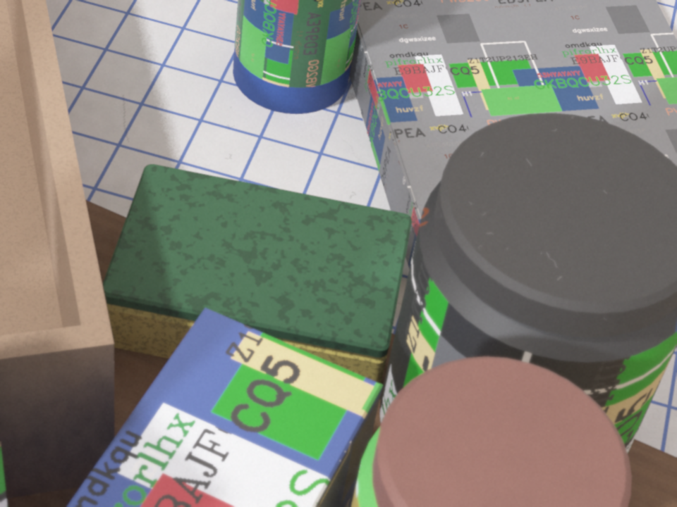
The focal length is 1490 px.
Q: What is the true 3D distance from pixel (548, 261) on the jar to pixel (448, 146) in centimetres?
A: 16
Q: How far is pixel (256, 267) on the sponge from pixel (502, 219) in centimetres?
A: 12
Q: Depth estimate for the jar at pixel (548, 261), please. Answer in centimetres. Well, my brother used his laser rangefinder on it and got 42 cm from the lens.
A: 42
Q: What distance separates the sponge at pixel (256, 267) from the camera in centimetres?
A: 52
